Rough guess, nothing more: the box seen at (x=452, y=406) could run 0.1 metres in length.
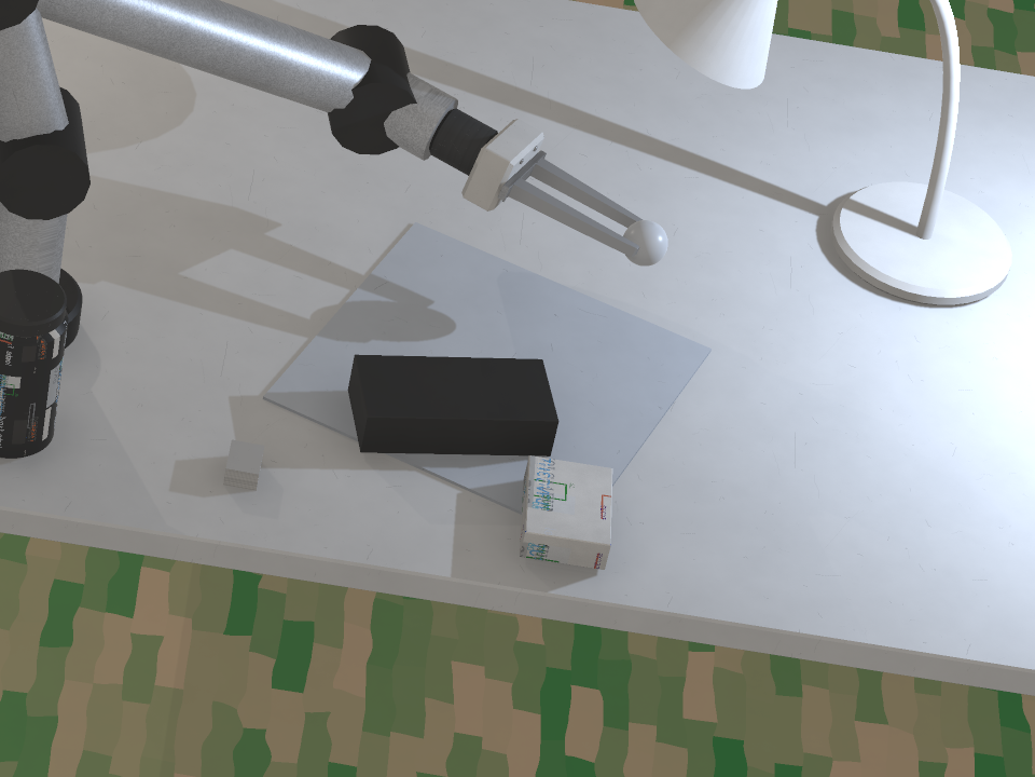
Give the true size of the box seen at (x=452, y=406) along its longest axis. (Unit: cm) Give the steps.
Distance from the camera ≈ 308.0 cm
Endpoints: (350, 403), (554, 407)
Size in the image = √((554 − 350)² + (407 − 403)²) = 204 px
Focal length ≈ 3870 px
True size = distance from the camera × size in the image / focal length = 308.0 × 204 / 3870 = 16.2 cm
